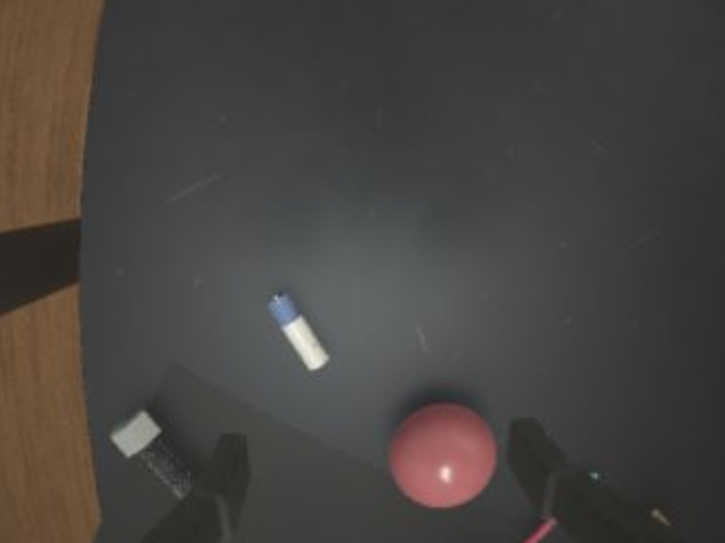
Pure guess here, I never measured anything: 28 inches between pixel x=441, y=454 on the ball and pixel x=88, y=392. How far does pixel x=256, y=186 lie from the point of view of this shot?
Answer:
11.2 inches.
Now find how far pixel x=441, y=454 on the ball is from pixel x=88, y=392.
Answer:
10 inches.
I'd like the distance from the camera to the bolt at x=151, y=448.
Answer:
11.6 inches.
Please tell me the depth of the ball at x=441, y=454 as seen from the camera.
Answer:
10 inches.
